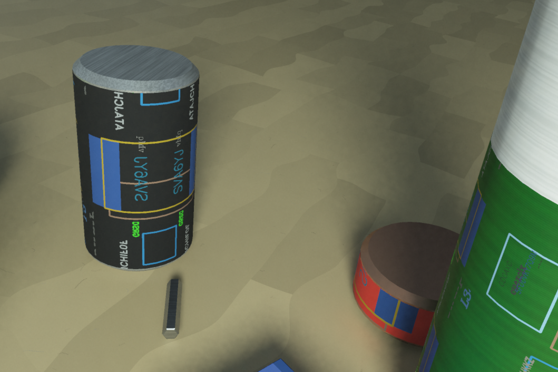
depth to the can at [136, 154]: 300 mm.
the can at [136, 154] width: 63 mm.
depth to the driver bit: 309 mm.
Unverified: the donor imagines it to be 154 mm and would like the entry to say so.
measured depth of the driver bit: 309 mm.
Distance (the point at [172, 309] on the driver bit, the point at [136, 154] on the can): 87 mm.
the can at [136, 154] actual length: 132 mm.
